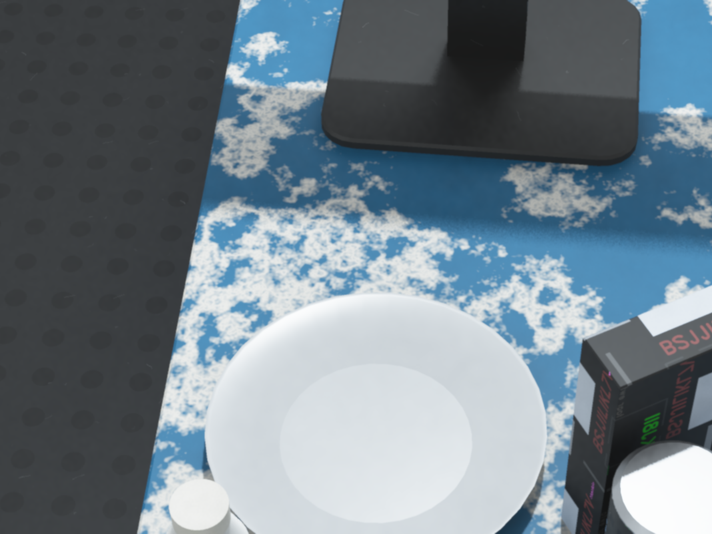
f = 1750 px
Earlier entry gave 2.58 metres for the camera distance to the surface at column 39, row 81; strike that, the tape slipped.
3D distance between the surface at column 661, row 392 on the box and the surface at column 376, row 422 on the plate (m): 0.23
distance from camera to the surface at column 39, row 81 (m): 2.19
